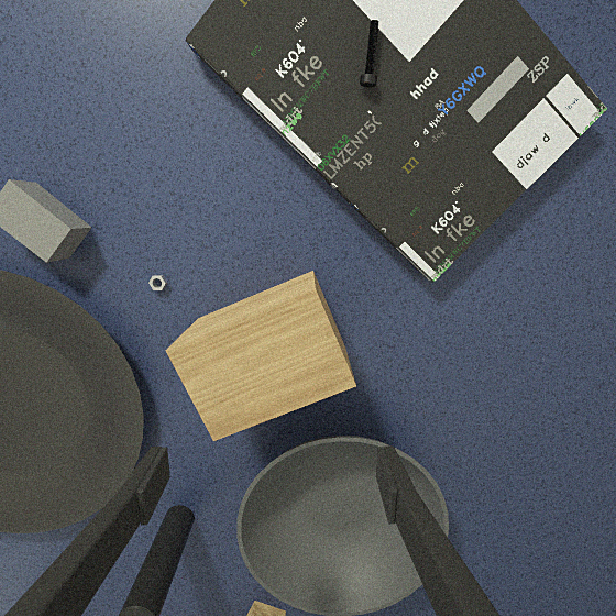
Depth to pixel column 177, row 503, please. Its depth is about 312mm.
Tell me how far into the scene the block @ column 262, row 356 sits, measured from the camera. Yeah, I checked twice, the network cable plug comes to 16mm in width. Approximately 215mm.
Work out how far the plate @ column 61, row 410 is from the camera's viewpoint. Estimated at 289mm.
